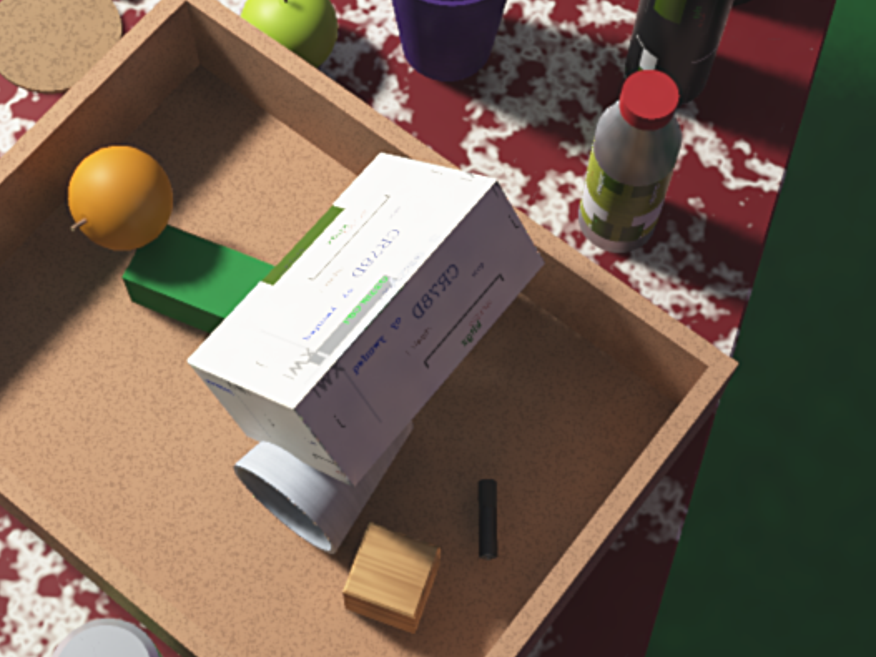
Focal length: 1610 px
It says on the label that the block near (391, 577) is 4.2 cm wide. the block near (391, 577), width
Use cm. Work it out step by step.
Real span ≈ 4.2 cm, as given
There's nothing to calculate: the width is 4.2 cm.
